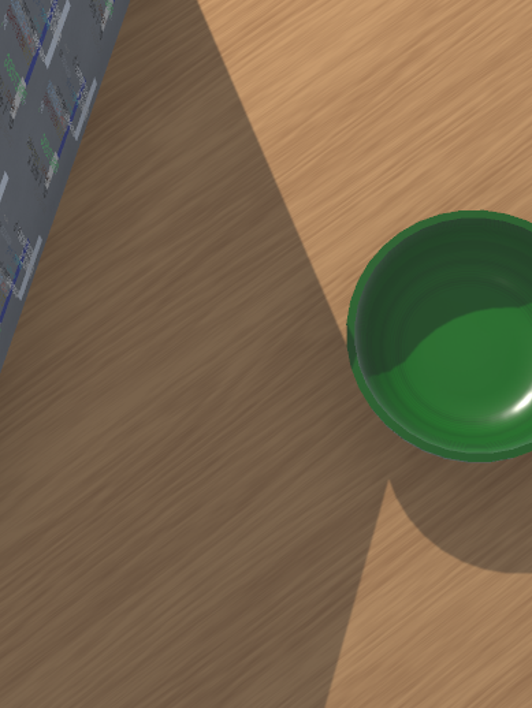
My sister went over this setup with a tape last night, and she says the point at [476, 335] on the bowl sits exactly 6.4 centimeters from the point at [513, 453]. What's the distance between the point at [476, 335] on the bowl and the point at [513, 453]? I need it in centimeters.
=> Using the given value, 6.4 centimeters.
